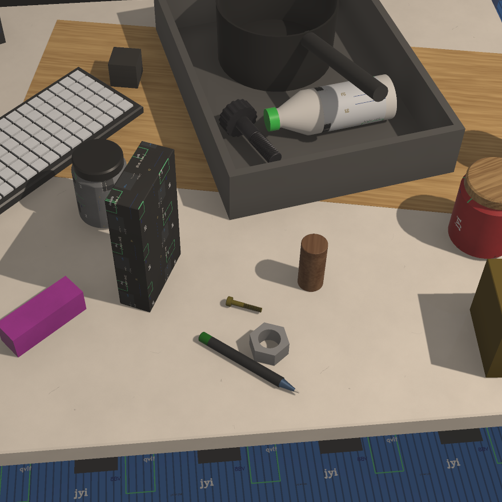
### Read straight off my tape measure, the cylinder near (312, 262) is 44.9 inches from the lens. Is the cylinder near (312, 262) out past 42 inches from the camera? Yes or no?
yes

